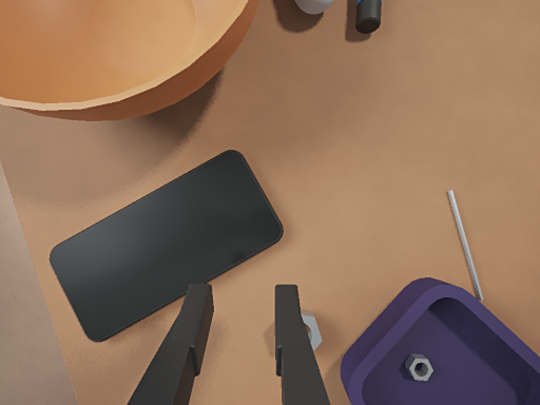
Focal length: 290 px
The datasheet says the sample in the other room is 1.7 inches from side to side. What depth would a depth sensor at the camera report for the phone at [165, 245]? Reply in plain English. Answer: 7.4 inches, roughly.
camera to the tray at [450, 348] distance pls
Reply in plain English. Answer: That's 7.4 inches.
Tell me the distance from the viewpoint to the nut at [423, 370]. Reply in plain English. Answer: I'd say 7.2 inches.
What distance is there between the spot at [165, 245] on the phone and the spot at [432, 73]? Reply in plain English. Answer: About 8.6 inches, straight-line.
